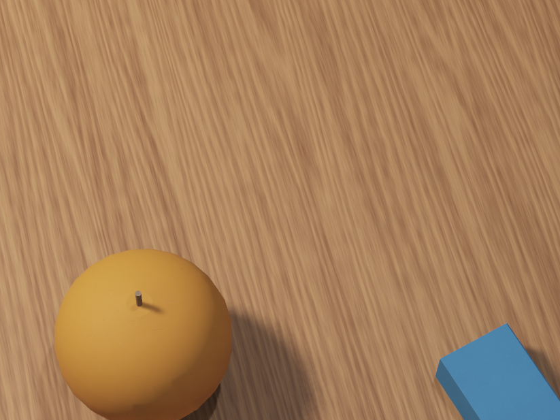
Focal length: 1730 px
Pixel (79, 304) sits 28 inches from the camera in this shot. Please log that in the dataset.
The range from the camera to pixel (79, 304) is 28 inches.
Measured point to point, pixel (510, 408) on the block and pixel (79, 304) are 7.4 inches apart.
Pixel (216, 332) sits 28.2 inches from the camera.
